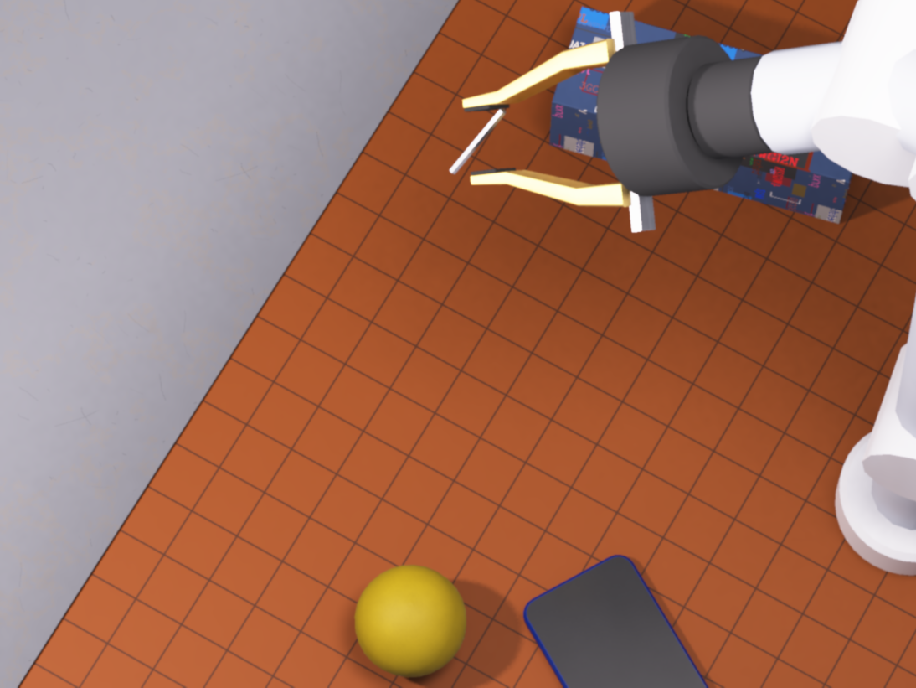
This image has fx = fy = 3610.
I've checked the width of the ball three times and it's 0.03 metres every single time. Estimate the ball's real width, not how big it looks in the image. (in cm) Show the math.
Real size = 3.0 cm (given)
Answer: 3.0 cm
